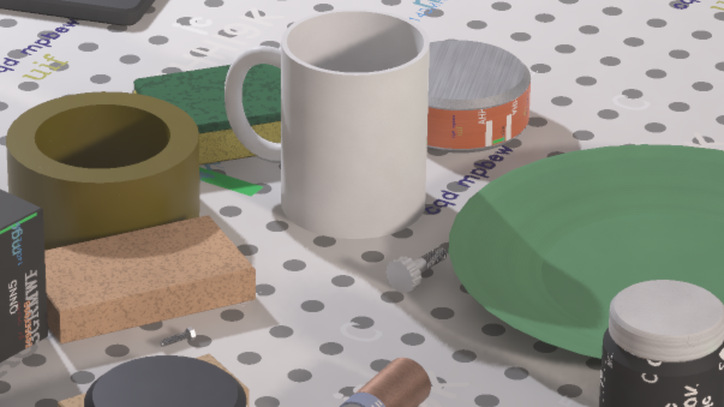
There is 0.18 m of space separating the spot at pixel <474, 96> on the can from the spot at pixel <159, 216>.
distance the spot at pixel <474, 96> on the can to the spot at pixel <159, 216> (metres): 0.18
